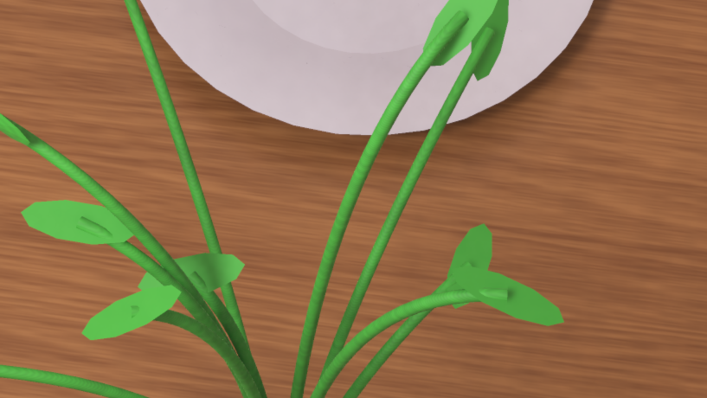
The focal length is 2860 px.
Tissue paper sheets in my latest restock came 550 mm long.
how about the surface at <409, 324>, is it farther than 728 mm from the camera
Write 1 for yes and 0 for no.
1
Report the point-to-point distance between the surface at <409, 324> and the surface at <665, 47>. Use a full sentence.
Between the surface at <409, 324> and the surface at <665, 47>, the distance is 291 mm.
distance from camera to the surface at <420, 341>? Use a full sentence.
The surface at <420, 341> sits 1140 mm from the camera.
